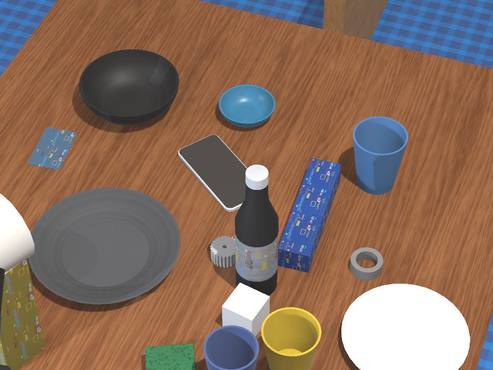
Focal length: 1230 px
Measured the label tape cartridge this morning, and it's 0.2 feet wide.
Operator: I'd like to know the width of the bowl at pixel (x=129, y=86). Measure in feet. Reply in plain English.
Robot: I'd put it at 0.5 feet.
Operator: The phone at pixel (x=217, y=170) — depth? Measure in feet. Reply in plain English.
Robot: 6.3 feet.
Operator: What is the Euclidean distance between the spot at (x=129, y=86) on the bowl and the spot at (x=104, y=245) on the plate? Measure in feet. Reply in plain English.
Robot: They're about 1.1 feet apart.
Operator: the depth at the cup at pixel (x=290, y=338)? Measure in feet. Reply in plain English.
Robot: Depth: 5.5 feet.
